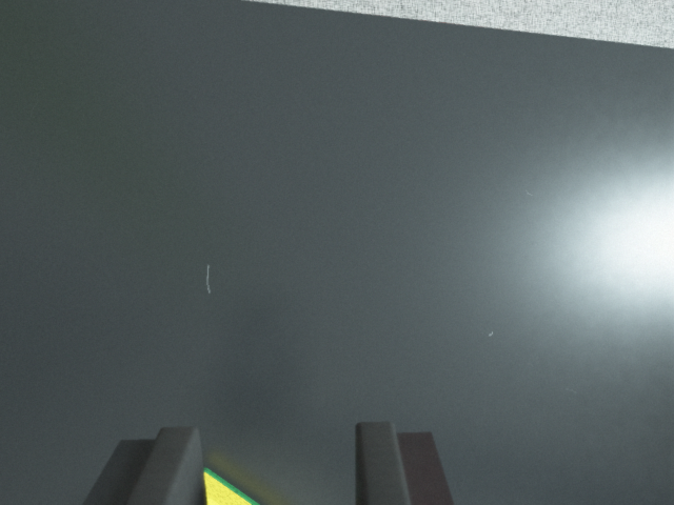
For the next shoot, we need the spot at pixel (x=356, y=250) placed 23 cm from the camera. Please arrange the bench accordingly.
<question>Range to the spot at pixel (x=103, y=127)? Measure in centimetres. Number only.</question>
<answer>24.4</answer>
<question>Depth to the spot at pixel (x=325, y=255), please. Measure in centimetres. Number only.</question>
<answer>25.3</answer>
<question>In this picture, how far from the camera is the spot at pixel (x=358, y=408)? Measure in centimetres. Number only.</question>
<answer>24.4</answer>
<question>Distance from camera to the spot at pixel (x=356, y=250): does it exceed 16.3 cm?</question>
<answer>Yes</answer>
